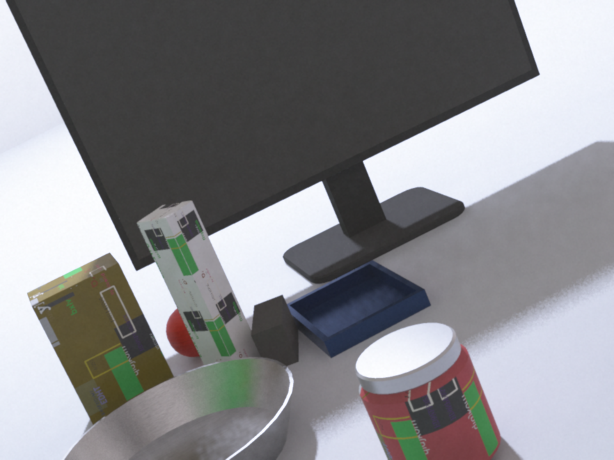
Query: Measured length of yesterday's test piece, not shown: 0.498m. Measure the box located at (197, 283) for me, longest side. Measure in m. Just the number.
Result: 0.177
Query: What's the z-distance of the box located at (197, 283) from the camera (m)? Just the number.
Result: 1.144
